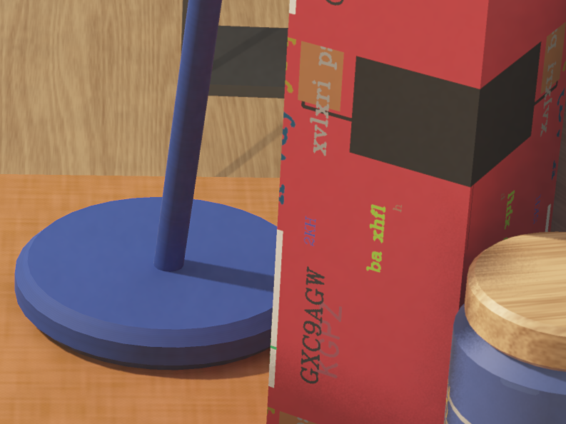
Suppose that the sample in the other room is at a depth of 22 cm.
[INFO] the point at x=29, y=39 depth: 332.2 cm.
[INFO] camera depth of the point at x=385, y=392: 79.9 cm.
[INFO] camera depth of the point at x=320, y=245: 79 cm.
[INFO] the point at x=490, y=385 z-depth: 72 cm.
